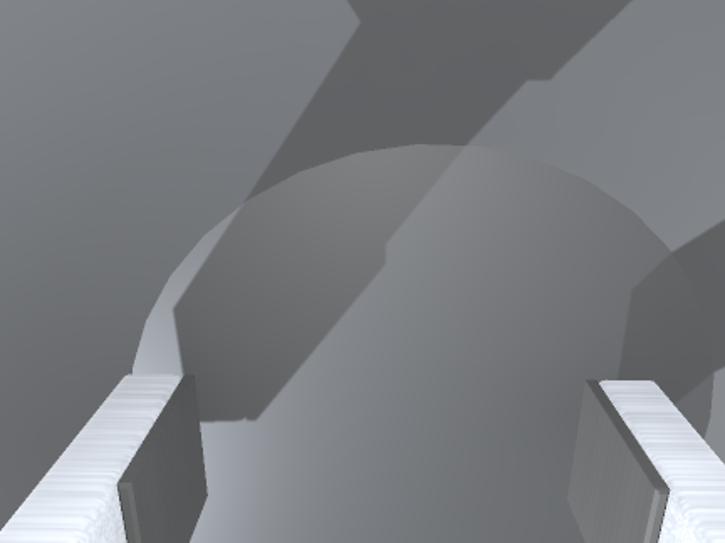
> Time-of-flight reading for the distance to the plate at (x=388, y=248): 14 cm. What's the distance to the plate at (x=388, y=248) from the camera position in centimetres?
14
